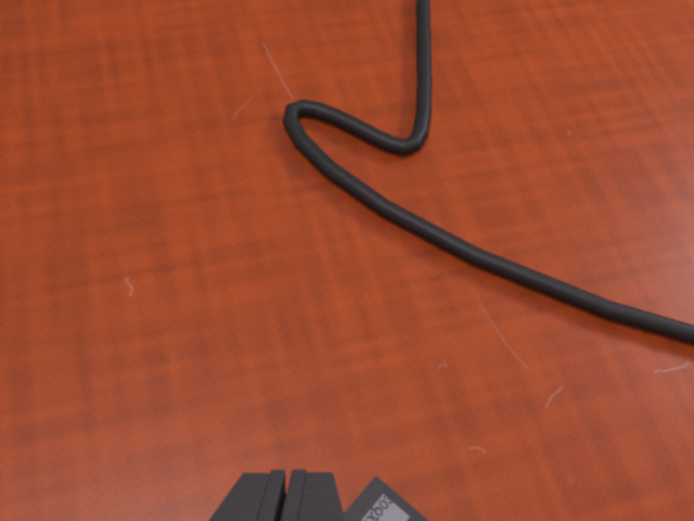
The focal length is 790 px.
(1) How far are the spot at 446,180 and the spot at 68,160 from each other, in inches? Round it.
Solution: Around 4 in
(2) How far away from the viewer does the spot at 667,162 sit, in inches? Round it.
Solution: Around 9 in
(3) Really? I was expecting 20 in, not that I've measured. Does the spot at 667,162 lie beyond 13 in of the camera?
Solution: No
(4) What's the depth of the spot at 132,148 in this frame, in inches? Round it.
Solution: Around 9 in
